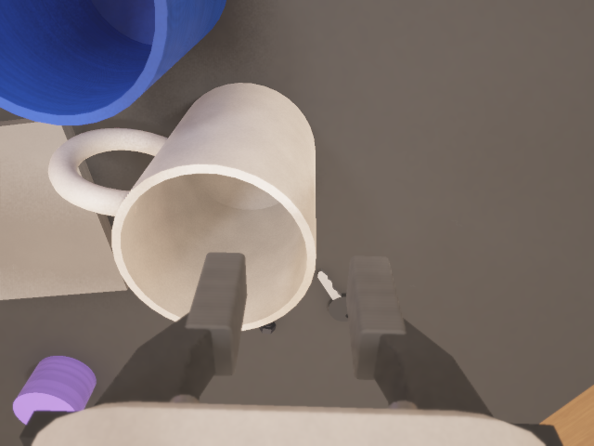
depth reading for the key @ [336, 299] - 28.7 cm
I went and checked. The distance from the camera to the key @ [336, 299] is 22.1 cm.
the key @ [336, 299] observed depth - 22.1 cm
